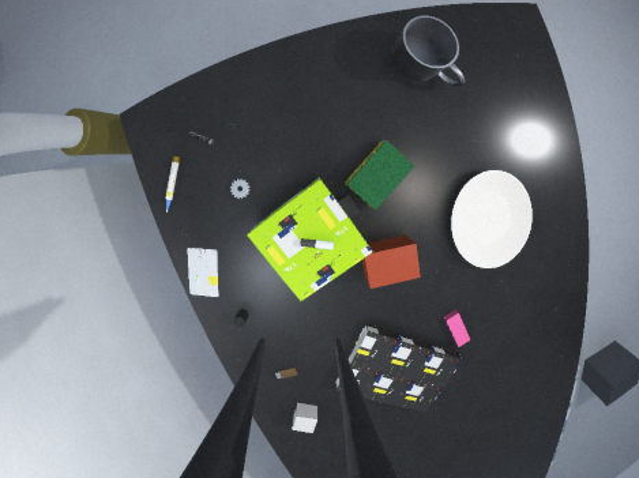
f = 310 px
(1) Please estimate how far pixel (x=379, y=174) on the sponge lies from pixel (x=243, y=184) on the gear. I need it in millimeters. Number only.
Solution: 205
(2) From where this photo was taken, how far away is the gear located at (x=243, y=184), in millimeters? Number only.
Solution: 469
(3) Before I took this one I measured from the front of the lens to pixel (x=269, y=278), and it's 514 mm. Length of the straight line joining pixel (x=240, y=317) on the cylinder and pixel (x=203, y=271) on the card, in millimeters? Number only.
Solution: 102
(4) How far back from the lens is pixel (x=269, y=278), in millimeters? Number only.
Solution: 514
